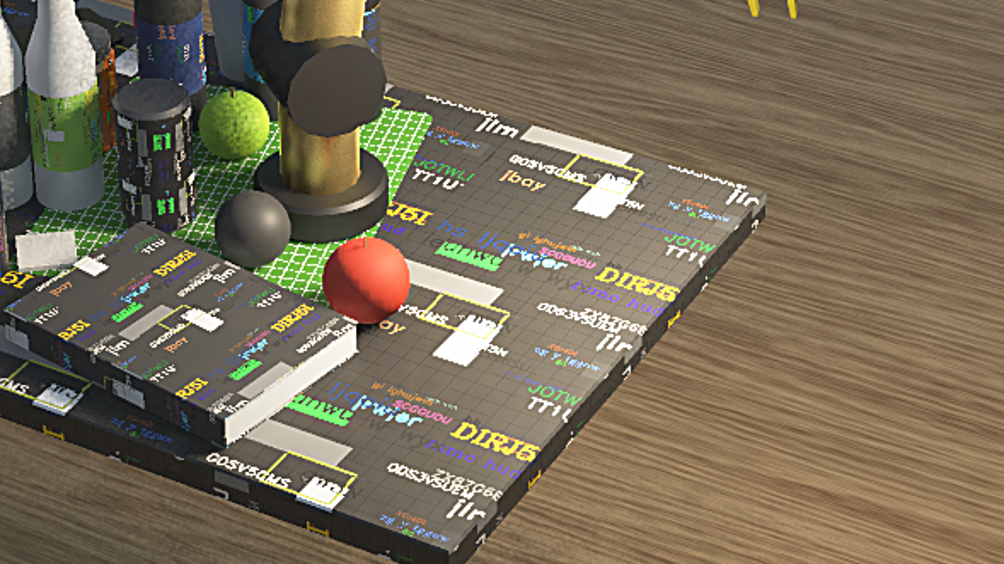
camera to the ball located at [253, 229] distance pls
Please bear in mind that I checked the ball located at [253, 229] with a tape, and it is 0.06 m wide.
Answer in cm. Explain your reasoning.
Actual size ≈ 6.0 cm (as stated)
Endpoints: (215, 229), (288, 229)
Size in the image = 288 − 215 = 73 px
Focal length ≈ 3170 px
Depth = focal length × actual size / size in the image = 3170 × 6.0 / 73 = 260.5 cm
